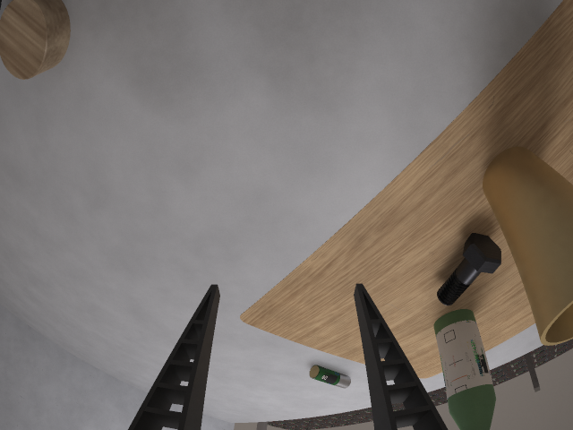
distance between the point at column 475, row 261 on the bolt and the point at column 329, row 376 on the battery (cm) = 28.2
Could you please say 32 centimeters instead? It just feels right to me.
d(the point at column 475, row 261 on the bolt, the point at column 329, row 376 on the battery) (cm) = 28.2
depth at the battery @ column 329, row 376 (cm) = 37.8
